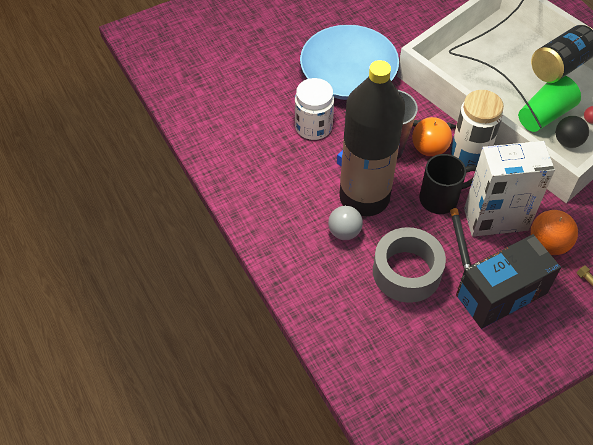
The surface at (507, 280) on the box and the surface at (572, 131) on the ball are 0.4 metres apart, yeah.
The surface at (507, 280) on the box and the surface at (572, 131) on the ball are 0.4 metres apart.
